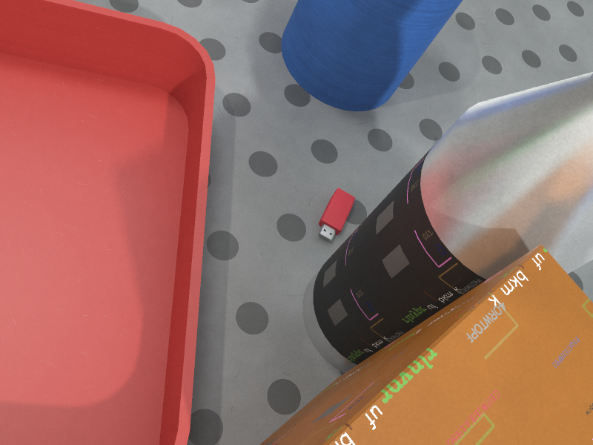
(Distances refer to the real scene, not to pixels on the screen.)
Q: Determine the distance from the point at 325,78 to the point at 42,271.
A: Around 187 mm.
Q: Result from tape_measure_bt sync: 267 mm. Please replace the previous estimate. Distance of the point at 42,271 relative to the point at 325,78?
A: 267 mm.
